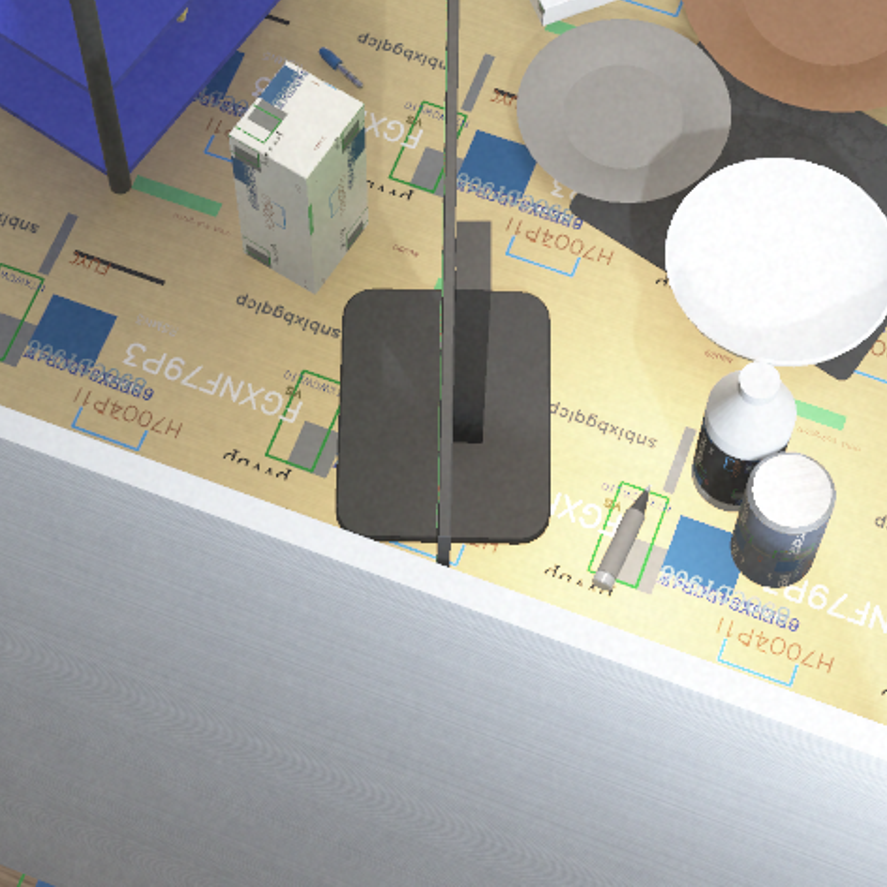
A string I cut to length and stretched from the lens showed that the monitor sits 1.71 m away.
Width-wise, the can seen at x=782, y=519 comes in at 0.05 m.
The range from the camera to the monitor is 1.71 m.
